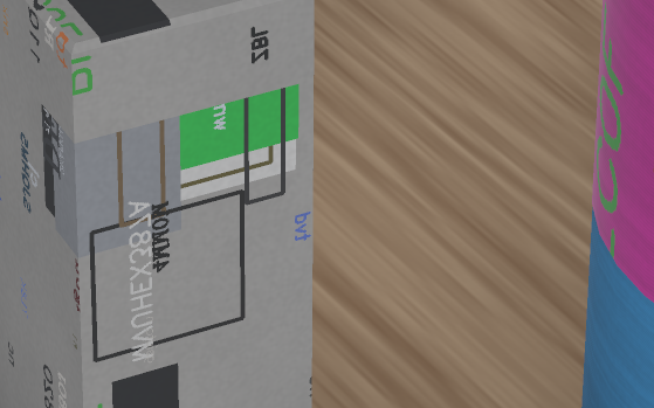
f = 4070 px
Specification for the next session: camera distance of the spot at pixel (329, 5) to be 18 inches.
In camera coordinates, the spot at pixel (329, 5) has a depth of 24 inches.
